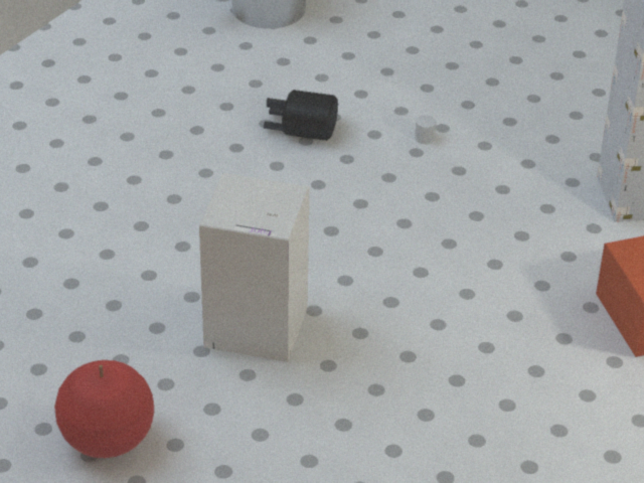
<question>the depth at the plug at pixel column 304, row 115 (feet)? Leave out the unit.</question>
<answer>5</answer>
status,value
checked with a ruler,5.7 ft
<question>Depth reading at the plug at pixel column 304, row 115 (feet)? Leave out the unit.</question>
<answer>5.7</answer>
